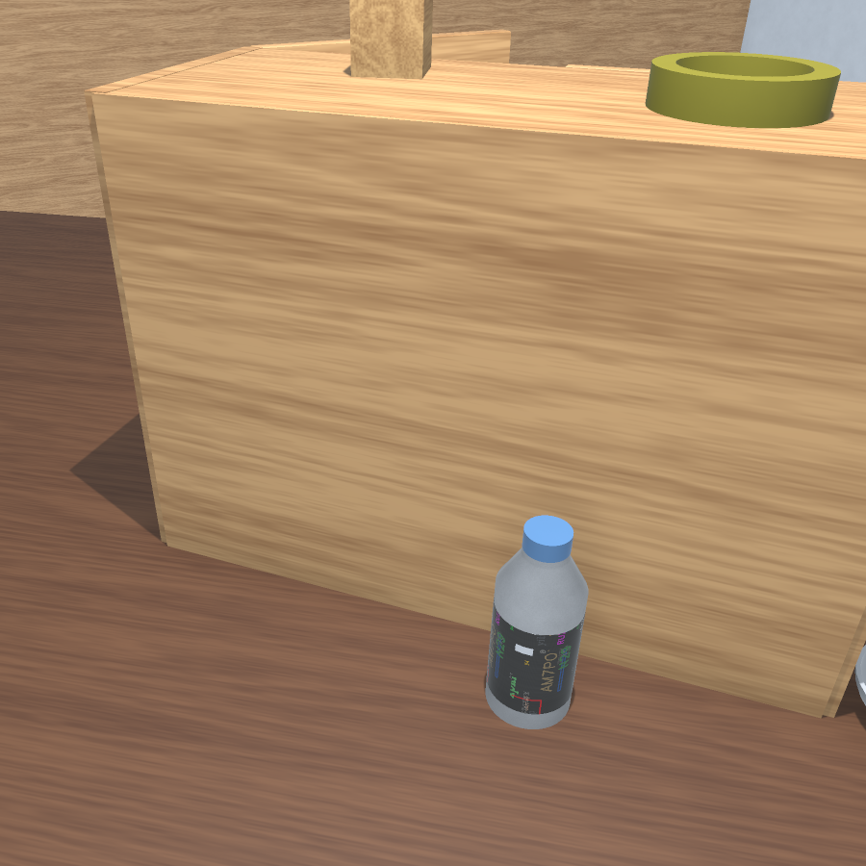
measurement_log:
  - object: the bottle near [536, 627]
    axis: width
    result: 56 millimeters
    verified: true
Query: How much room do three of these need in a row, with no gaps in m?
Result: It works out to 0.168 m.
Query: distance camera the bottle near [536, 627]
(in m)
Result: 0.522 m from the camera.
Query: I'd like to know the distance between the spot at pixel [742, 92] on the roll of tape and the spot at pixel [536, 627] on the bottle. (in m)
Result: 0.321 m
